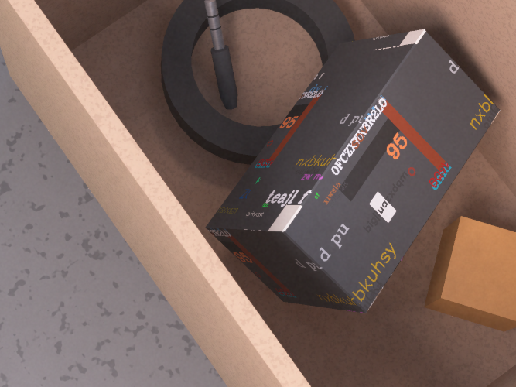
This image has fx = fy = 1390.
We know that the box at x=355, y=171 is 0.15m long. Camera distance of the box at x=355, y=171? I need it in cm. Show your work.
Actual size: about 15.0 cm (from the question)
Endpoints: (271, 289), (445, 51)
Apparent size = sqrt((445 - 271)^2 + (289 - 51)^2) = 295 px
Depth = focal length * actual size / apparent size = 1390 * 15.0 / 295 = 70.7 cm
